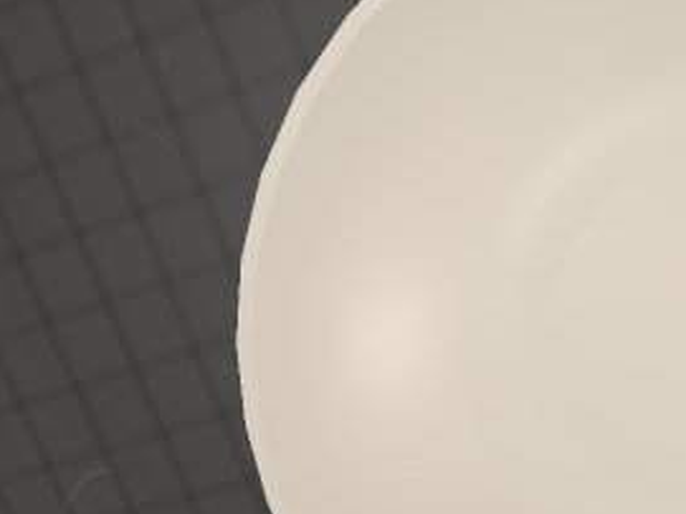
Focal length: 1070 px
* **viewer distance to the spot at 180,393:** 263 mm.
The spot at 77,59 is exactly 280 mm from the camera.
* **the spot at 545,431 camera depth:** 247 mm.
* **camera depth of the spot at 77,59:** 280 mm.
